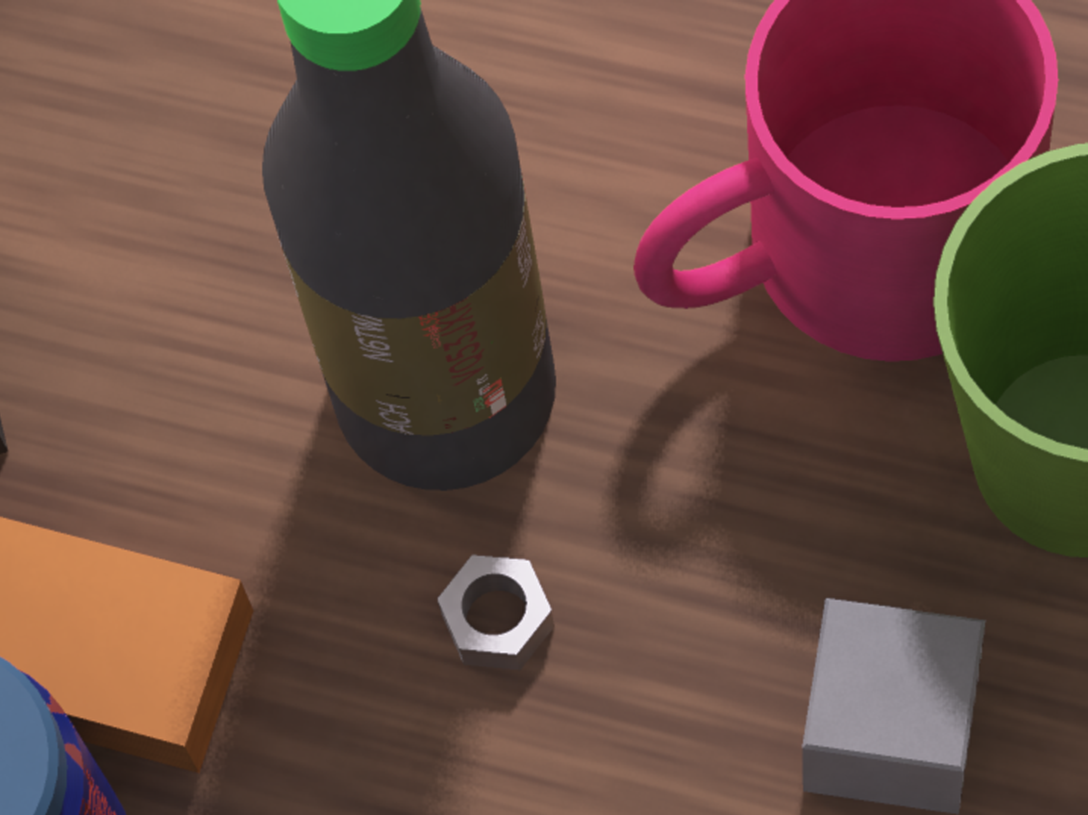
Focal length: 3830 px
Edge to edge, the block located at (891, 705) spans 4 cm.
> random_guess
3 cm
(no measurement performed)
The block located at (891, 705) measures 4 cm across.
